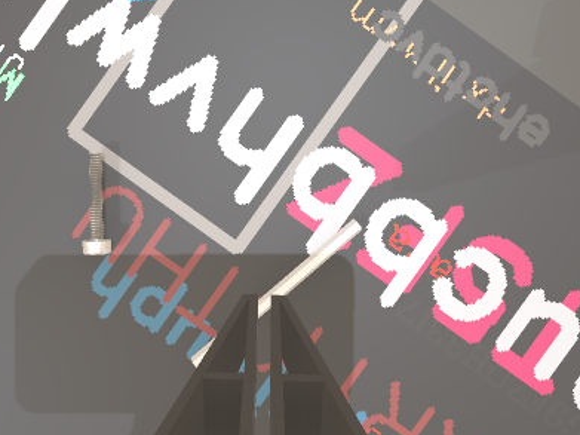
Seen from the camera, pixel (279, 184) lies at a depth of 15.1 centimeters.
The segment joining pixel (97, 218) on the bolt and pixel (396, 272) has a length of 8.4 centimeters.
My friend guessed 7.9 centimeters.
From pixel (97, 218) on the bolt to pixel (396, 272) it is 8.4 centimeters.
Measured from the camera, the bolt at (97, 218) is 14.4 centimeters away.
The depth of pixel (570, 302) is 15.9 centimeters.
